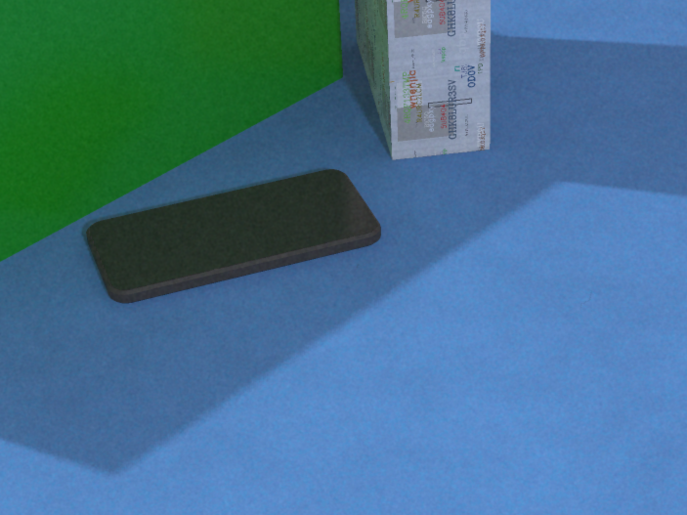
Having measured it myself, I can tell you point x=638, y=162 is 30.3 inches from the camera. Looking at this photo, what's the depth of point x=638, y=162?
It's 30.3 inches.
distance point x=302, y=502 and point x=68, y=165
8.6 inches
